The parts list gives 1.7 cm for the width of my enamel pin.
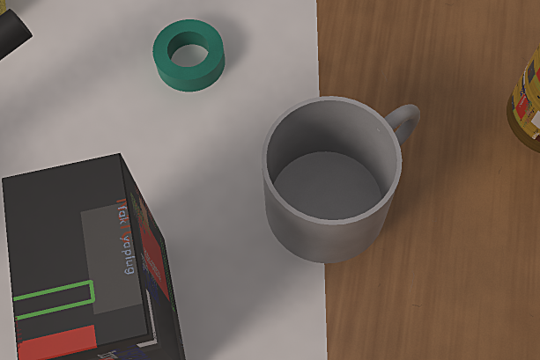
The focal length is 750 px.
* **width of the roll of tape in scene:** 5.2 cm
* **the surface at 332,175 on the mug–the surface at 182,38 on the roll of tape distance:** 16.2 cm
